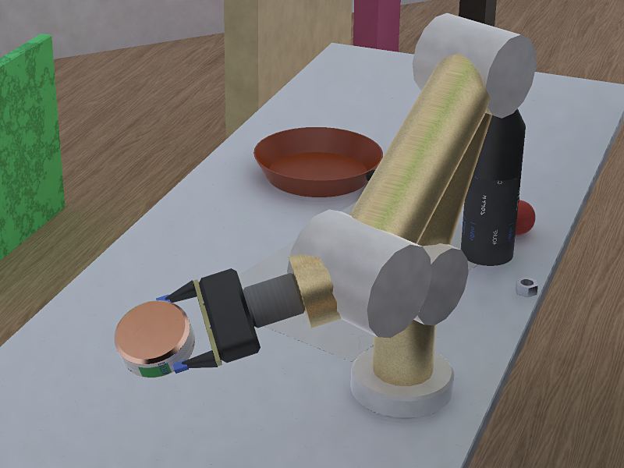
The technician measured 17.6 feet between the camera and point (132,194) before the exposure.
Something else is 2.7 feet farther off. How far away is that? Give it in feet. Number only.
20.3
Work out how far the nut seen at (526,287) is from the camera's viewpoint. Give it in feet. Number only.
9.4
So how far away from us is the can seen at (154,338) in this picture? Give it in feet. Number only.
6.5
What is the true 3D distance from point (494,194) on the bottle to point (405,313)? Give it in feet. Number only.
3.1
